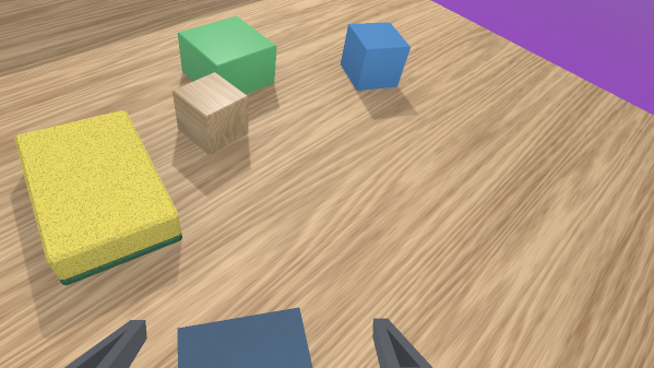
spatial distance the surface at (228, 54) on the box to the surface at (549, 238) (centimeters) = 30.9
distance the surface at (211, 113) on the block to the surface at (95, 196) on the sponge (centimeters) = 9.8
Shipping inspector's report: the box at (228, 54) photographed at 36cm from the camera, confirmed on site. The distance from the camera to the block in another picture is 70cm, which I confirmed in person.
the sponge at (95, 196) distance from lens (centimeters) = 25.9
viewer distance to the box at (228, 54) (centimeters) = 36
